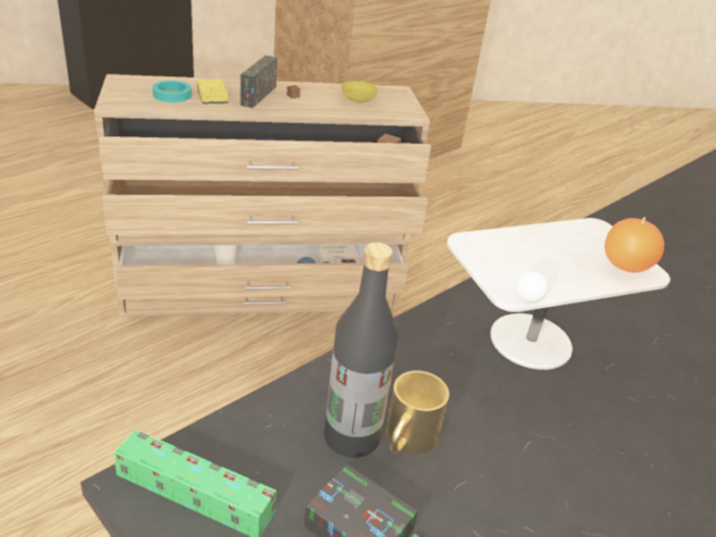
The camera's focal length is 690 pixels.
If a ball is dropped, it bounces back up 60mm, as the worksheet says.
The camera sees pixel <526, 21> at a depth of 3841mm.
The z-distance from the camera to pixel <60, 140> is 3117mm.
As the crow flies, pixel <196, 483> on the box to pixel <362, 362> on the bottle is 237mm.
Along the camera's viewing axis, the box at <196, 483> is 799mm out.
